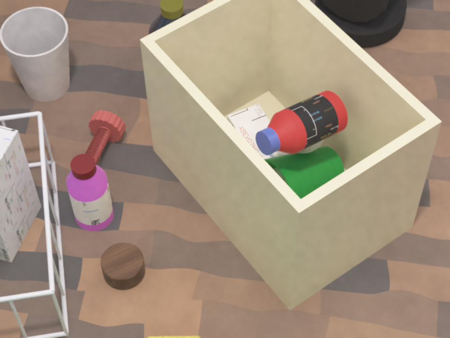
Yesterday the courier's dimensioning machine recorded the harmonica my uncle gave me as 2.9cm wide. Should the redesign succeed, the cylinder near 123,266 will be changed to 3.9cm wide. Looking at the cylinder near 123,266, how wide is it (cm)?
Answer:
Around 5.2cm
